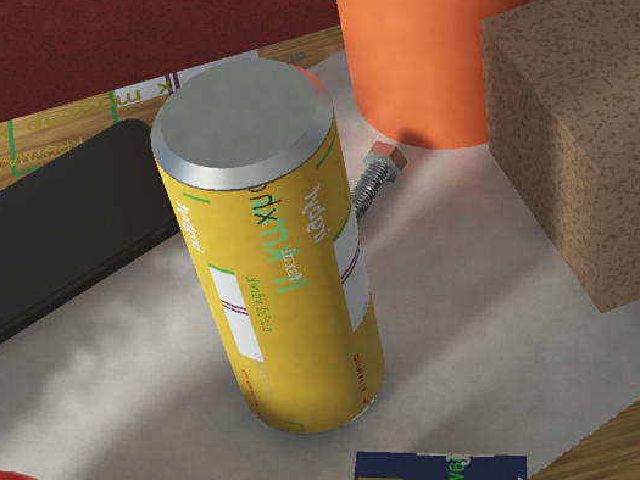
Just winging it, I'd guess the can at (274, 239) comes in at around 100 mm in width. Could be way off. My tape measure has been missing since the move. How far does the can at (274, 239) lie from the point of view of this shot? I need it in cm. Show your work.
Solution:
Physical size ~ 5.1 cm
Edges: (194, 263), (358, 230)
Apparent size = sqrt((358 - 194)**2 + (263 - 230)**2) = 167 px
Focal length ~ 1150 px
Depth = focal length * physical size / apparent size = 1150 * 5.1 / 167 = 35.1 cm
